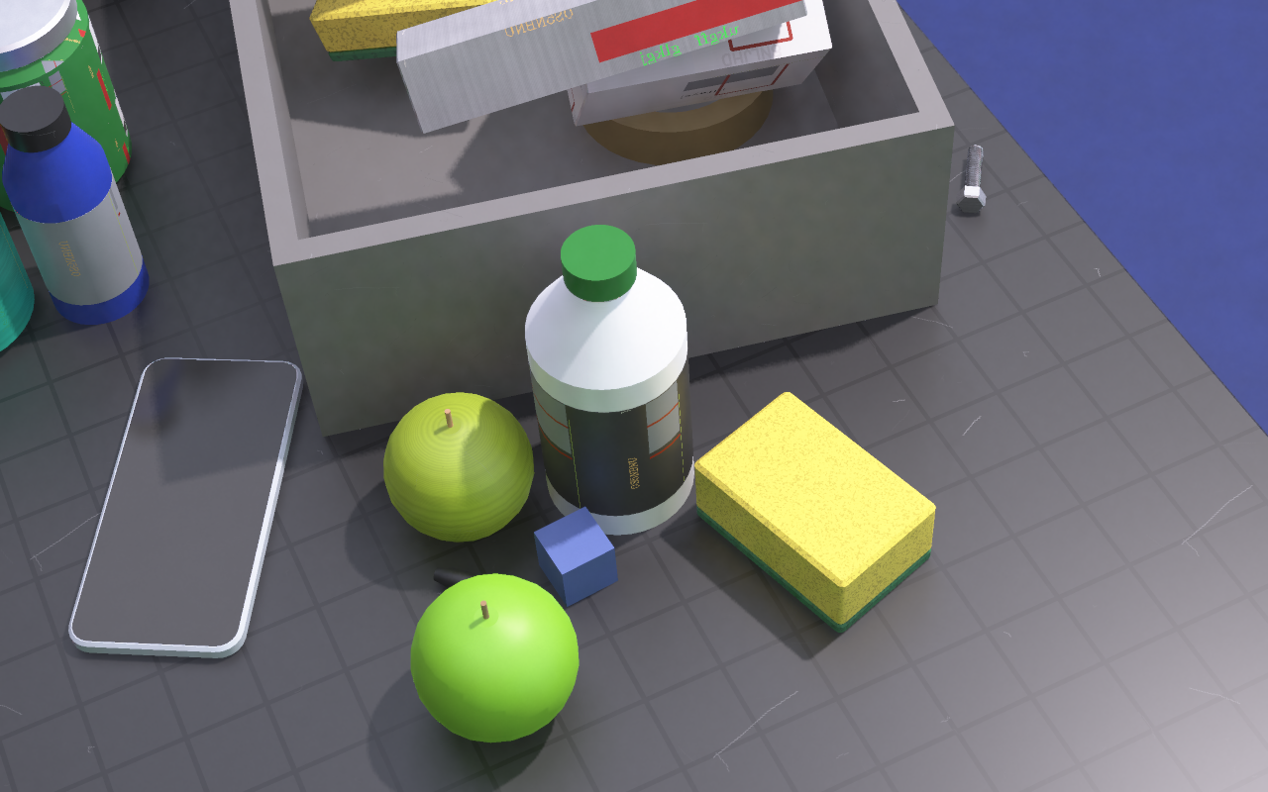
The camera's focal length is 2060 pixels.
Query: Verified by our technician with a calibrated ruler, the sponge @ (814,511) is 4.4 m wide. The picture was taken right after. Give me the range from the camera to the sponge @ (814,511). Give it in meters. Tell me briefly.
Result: Roughly 0.87 m.
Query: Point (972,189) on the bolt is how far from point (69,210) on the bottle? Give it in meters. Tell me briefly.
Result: Just about 0.43 m.
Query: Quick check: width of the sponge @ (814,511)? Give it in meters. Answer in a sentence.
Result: I think there's been a mix-up: it looks like 0.07 m, not 4.4 m.
